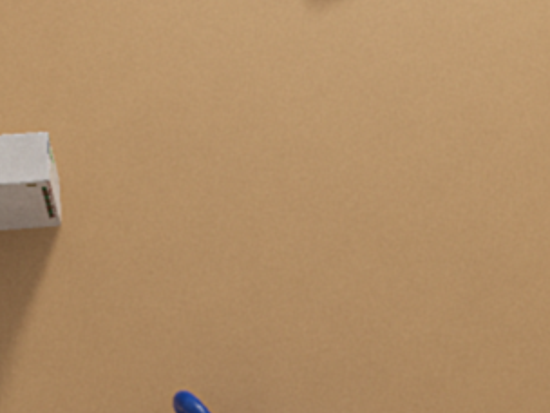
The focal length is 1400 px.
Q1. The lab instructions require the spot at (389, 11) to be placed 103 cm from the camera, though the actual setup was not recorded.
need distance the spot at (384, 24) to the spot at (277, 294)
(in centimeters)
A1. 19 cm.

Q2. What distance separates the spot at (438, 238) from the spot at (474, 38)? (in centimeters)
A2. 13 cm.

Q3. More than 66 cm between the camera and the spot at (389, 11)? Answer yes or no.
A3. Yes.

